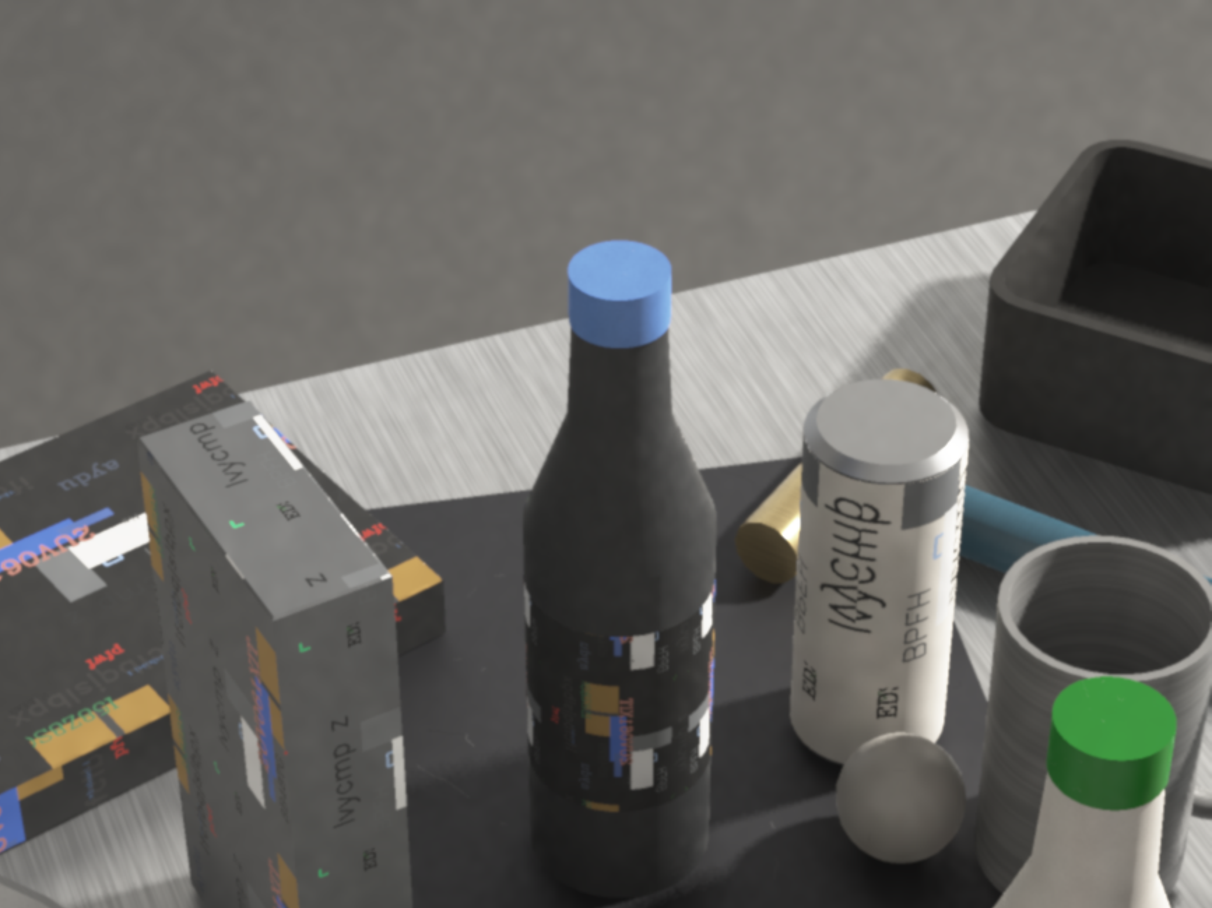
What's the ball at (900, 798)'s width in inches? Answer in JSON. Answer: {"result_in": 1.6}
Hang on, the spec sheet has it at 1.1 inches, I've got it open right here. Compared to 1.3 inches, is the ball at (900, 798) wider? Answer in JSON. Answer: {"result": false}
